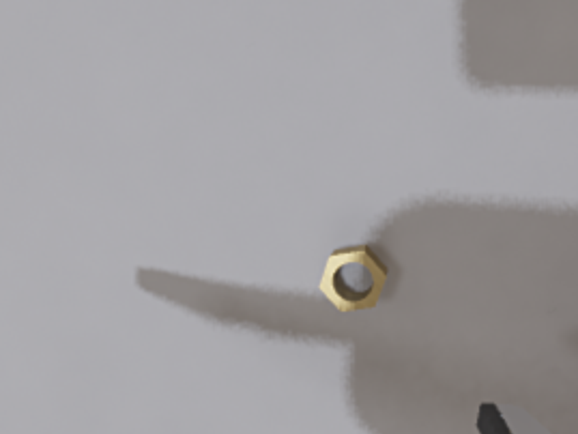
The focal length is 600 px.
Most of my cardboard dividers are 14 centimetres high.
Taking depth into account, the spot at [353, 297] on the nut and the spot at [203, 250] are 3.8 centimetres apart.
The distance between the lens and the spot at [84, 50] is 14 centimetres.
